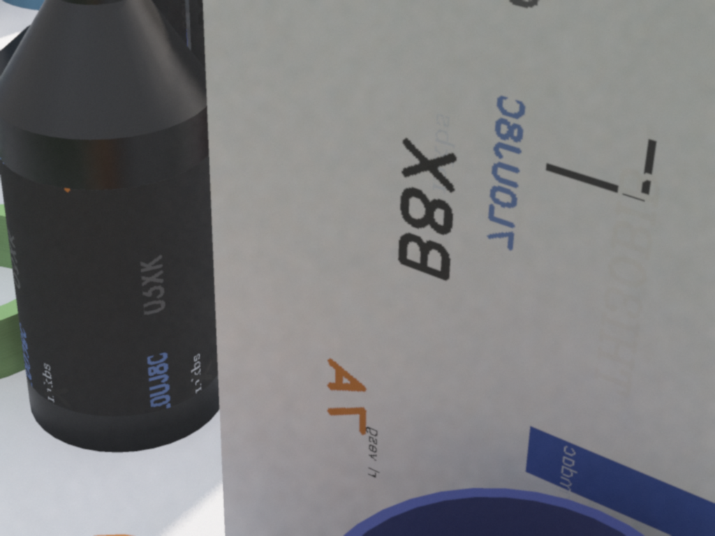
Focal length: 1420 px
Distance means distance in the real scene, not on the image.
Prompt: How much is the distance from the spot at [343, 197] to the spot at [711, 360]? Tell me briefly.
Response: Estimated: 9.3 cm.

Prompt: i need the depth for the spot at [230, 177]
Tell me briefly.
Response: 35 cm or so.

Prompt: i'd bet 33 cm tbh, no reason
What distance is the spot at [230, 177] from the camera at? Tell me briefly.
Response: The camera is 35 cm from the spot at [230, 177].

